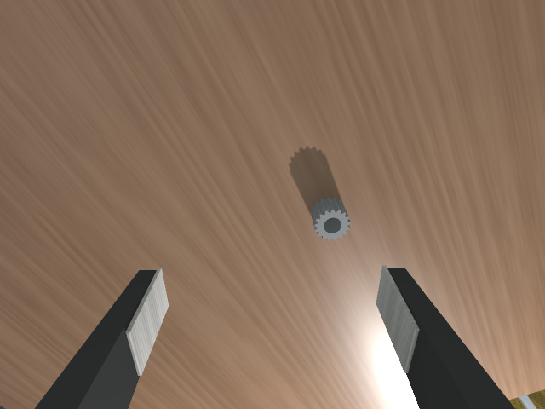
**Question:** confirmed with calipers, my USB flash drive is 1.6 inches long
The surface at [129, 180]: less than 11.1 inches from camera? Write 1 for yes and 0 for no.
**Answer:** 1

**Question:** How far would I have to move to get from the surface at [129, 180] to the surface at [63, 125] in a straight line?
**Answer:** about 2.1 inches

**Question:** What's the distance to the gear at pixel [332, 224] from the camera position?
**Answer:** about 9.8 inches

